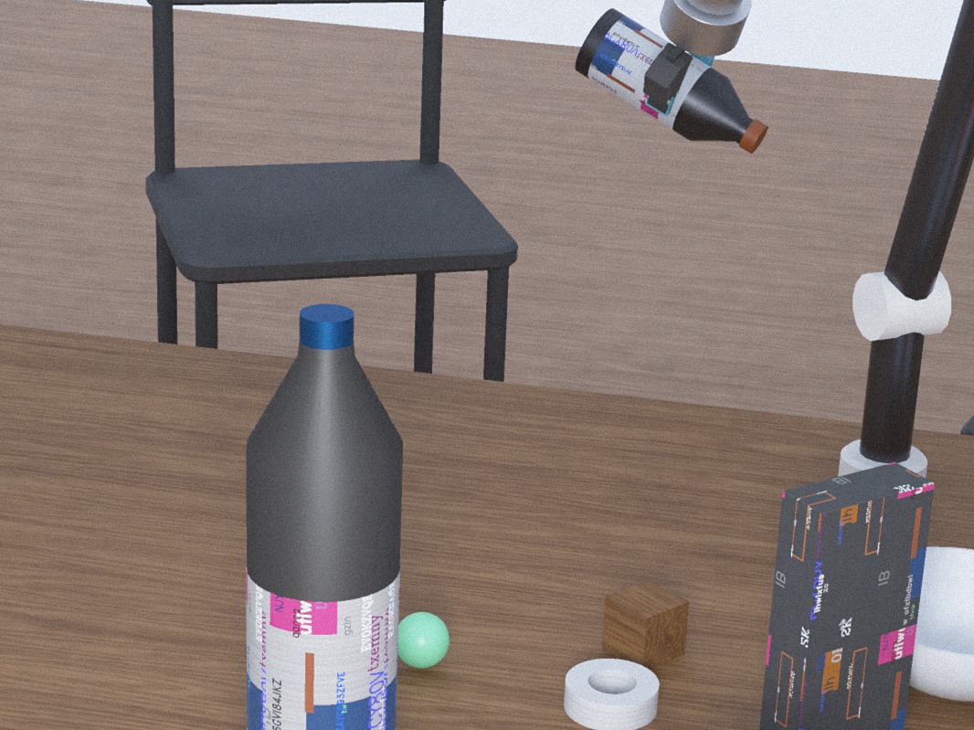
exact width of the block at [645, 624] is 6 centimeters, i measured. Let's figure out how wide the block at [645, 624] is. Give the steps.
True span ~ 6.0 cm, as given
Answer: 6.0 cm
